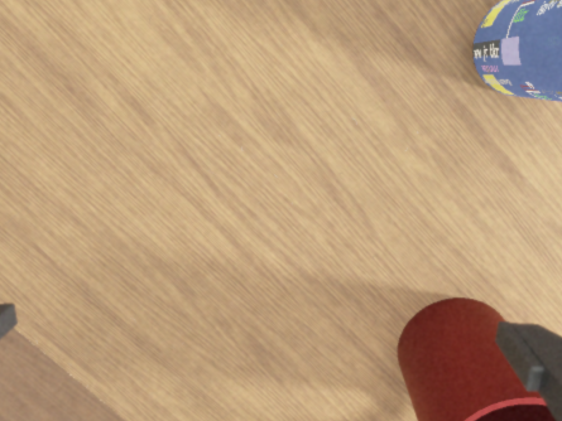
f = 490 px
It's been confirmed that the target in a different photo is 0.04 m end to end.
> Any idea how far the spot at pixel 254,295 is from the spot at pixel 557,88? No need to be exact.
0.2 m
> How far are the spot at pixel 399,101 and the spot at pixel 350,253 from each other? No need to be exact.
0.1 m
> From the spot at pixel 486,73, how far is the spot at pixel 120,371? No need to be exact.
0.29 m
